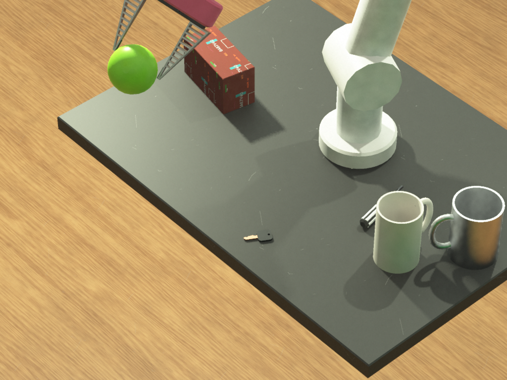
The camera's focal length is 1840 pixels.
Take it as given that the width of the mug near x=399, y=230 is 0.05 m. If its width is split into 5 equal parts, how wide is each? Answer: 0.01 m
